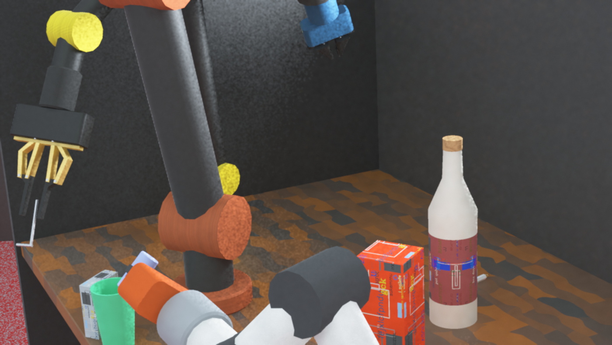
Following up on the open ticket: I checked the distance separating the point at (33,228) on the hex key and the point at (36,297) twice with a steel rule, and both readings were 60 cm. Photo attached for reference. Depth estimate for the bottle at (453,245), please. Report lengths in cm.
208 cm
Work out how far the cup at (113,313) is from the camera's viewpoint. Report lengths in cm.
206 cm
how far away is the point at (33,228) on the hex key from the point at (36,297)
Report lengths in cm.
60 cm
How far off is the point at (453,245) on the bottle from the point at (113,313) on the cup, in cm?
69 cm
